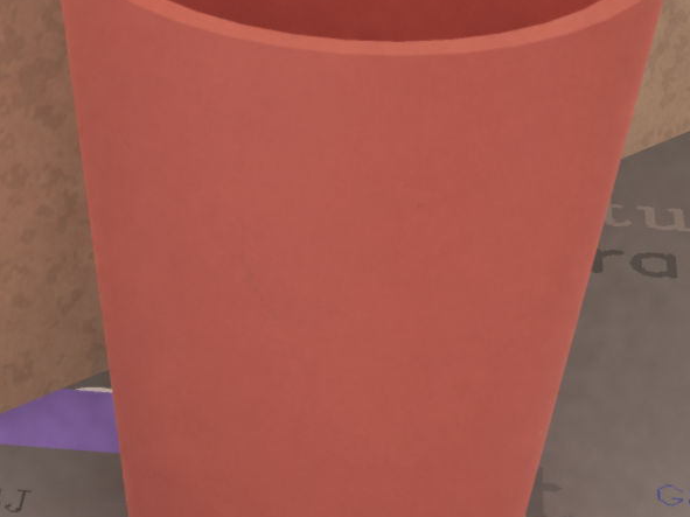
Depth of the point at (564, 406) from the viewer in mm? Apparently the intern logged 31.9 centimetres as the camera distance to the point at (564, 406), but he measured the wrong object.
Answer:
373 mm
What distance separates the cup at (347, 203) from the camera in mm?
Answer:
290 mm
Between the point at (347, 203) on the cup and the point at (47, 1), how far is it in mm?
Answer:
66 mm
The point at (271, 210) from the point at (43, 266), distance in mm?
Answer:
73 mm
